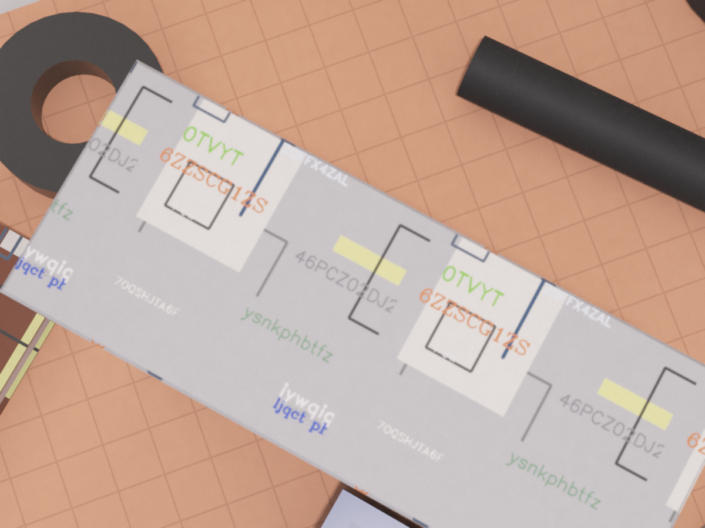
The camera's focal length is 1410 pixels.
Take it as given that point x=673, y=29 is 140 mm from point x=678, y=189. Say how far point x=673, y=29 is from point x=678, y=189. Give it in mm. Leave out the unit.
140
